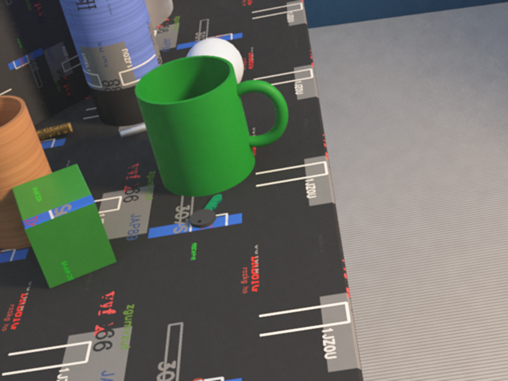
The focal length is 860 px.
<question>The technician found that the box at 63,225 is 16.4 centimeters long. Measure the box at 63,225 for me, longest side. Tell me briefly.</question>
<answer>The true length of the box at 63,225, not its pixel size, is 16.4 centimeters.</answer>
